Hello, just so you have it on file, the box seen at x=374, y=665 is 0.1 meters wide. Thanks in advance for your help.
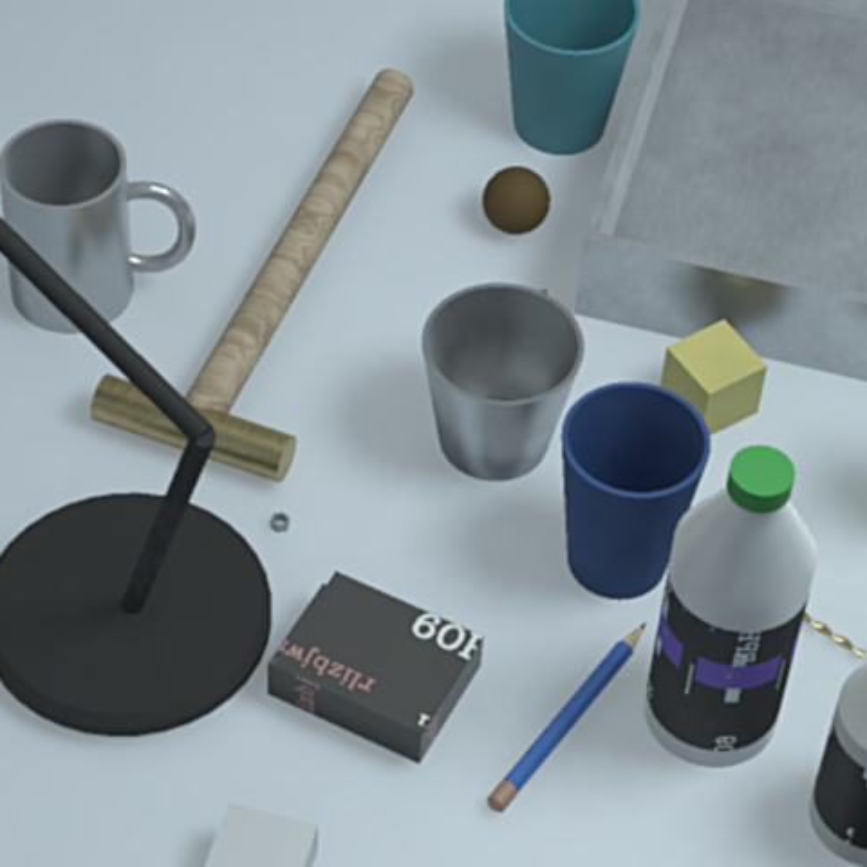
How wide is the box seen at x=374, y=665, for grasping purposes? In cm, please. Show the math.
Physical span ~ 10.0 cm (from the question)
So the width is 10.0 cm.
